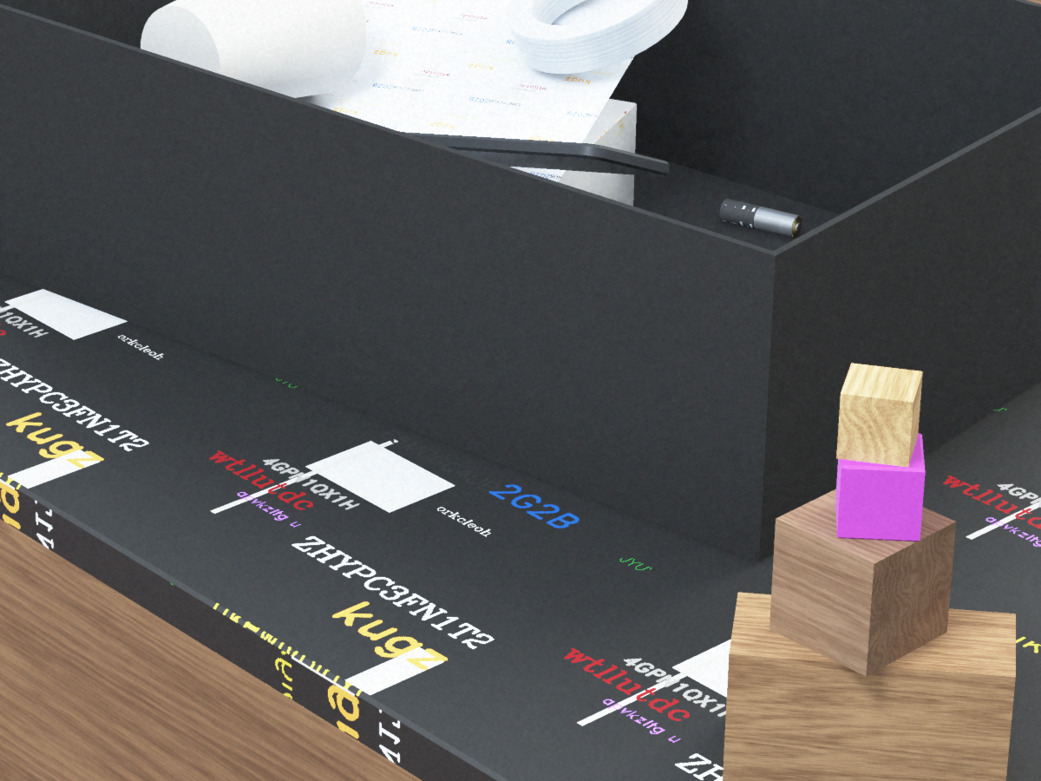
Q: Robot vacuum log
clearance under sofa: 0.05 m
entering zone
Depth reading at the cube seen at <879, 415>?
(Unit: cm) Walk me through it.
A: Physical size: about 3.4 cm
Endpoints: (839, 410), (919, 419)
Apparent size = sqrt((919 - 839)^2 + (419 - 410)^2) = 81 px
Focal length: about 3450 px
Depth = focal length * physical size / apparent size = 3450 * 3.4 / 81 = 144.8 cm
